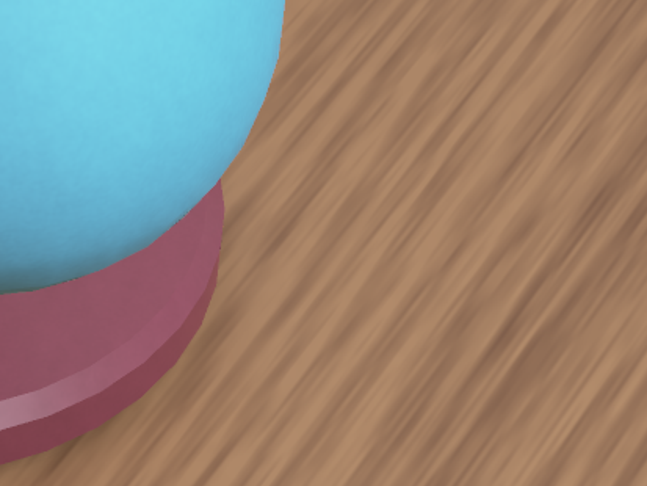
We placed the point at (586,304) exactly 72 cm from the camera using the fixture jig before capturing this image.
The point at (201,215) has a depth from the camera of 70.2 cm.
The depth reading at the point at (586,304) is 72 cm.
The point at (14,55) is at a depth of 43.5 cm.
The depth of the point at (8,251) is 45.5 cm.
